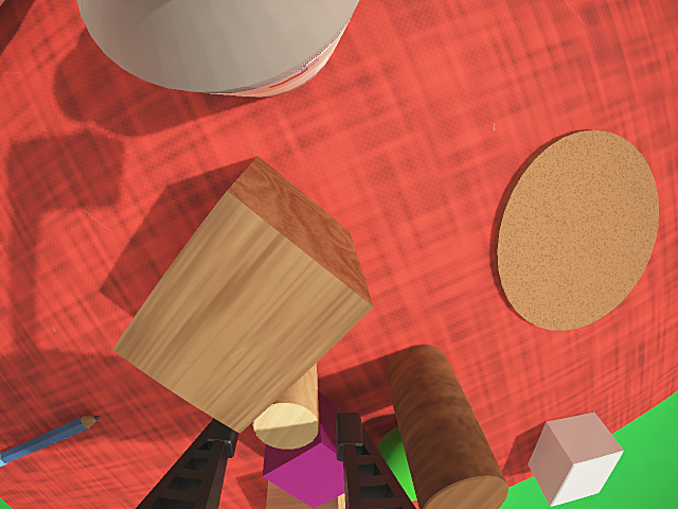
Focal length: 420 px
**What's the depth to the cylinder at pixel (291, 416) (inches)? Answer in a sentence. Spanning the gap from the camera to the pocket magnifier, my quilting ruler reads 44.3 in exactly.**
Along the camera's viewing axis, the cylinder at pixel (291, 416) is 5.1 in out.

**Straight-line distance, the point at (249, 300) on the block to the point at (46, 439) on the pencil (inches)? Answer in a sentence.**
The 3D distance between the point at (249, 300) on the block and the point at (46, 439) on the pencil comes to 7.7 in.

